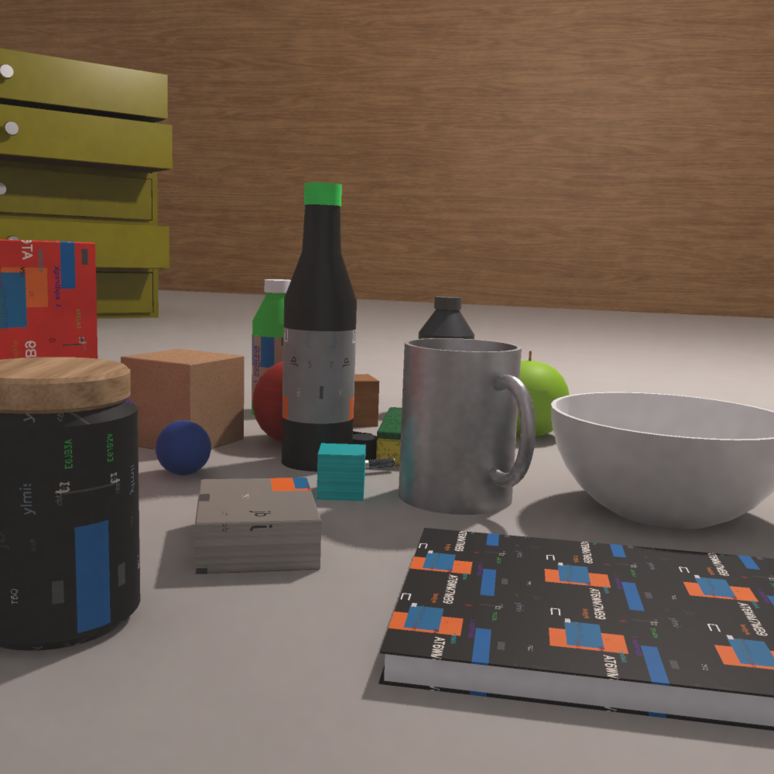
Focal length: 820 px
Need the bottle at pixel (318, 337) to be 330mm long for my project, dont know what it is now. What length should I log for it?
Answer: 231mm
